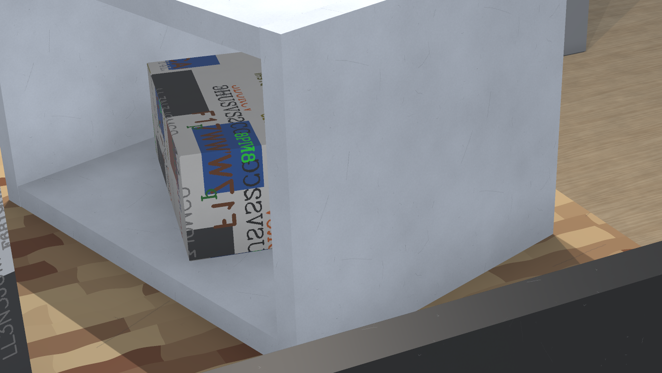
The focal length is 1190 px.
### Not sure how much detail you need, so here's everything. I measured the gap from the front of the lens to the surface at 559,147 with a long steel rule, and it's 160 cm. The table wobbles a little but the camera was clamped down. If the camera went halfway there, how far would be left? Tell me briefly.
It works out to 80 cm.

